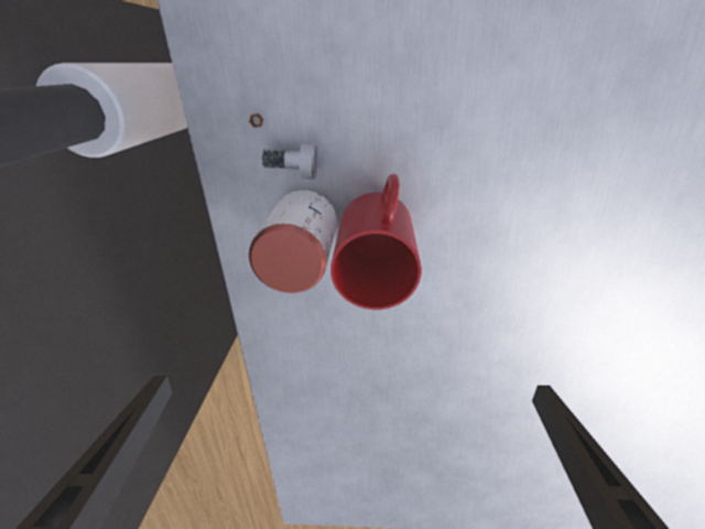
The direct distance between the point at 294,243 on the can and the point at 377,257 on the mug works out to 14.7 cm.
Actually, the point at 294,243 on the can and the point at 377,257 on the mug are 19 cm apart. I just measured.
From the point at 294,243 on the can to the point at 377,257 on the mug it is 19 cm.
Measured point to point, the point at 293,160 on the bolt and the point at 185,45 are 19.4 cm apart.
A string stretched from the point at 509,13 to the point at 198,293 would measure 125.2 cm.
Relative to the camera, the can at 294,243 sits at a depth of 44 cm.
